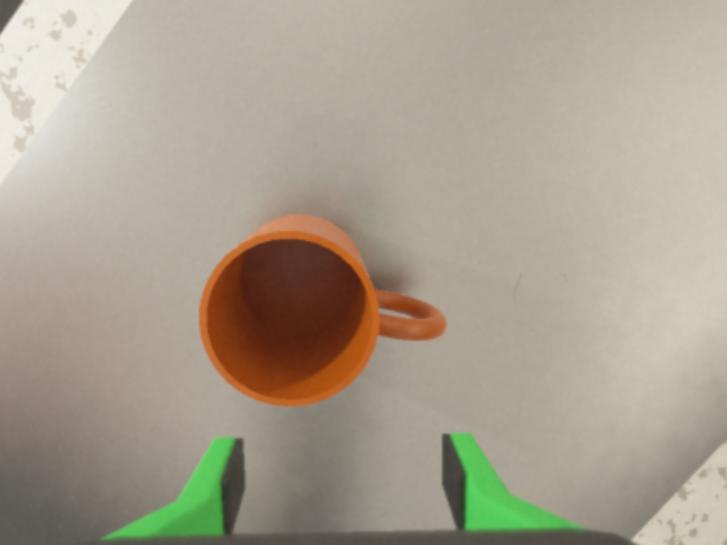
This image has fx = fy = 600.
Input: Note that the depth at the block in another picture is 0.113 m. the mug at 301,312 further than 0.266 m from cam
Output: Yes.
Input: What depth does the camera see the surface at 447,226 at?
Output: 0.337 m.
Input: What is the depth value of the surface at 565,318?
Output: 0.35 m.
